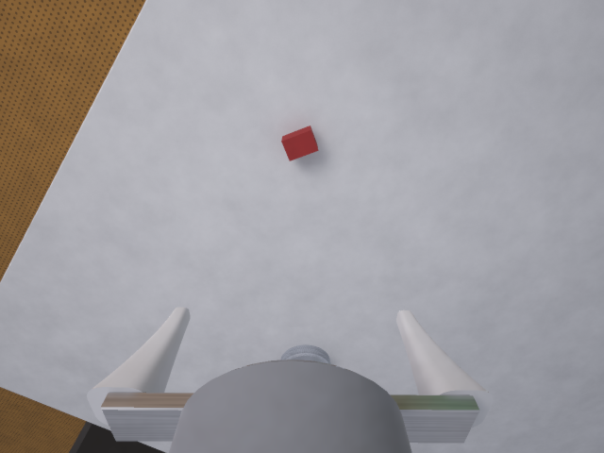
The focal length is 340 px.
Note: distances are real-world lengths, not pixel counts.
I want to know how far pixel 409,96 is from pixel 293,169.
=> 15.9 centimetres
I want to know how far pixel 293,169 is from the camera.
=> 43.1 centimetres
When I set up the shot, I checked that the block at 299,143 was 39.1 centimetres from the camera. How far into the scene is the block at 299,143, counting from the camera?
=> 39.1 centimetres
